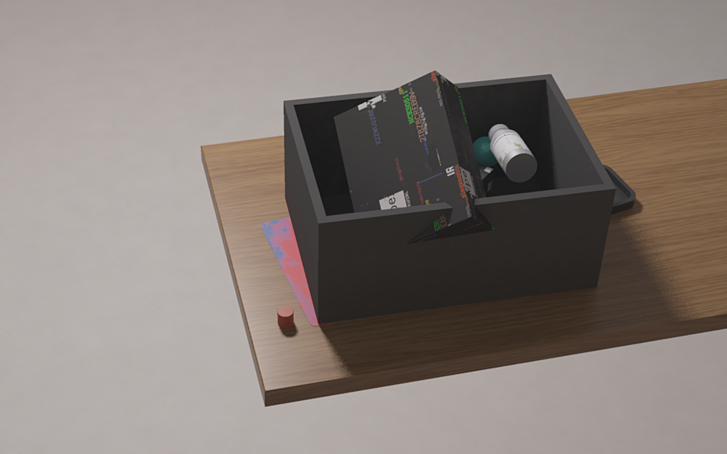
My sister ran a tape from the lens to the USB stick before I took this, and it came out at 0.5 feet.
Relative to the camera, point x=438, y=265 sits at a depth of 5.5 feet.
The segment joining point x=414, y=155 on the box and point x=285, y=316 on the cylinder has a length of 0.9 feet.
